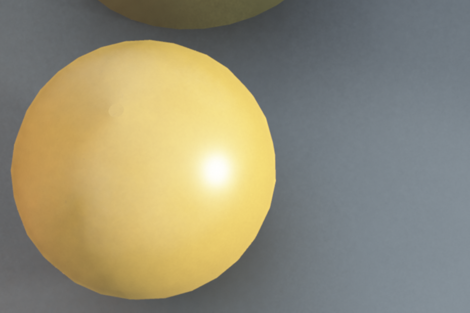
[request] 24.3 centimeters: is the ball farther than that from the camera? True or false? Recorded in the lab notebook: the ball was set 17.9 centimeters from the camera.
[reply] false
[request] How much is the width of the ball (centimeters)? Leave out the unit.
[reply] 6.3
